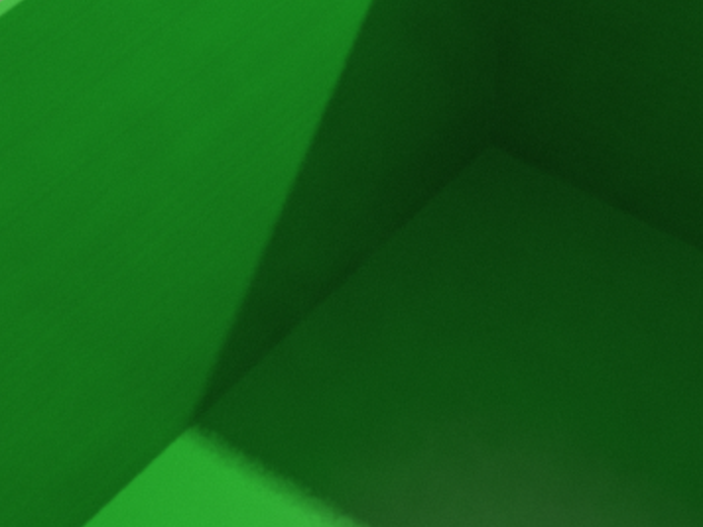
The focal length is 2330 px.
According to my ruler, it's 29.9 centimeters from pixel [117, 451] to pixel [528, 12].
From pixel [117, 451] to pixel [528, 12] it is 29.9 centimeters.
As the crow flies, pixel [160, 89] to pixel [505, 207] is 30.2 centimeters.
